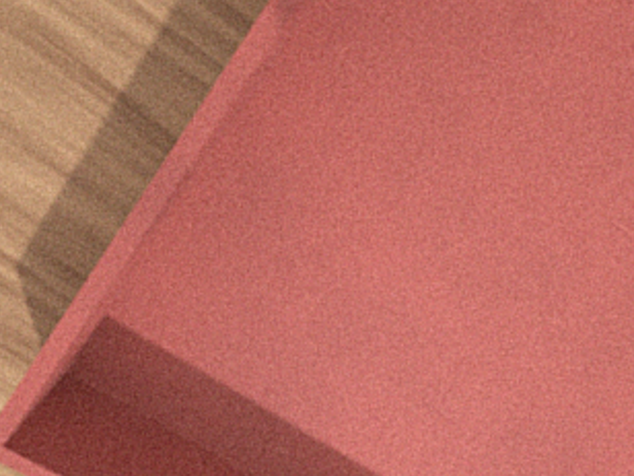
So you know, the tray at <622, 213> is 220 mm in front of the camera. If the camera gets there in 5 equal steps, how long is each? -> That would be 44 mm.
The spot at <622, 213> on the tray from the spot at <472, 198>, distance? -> 49 mm
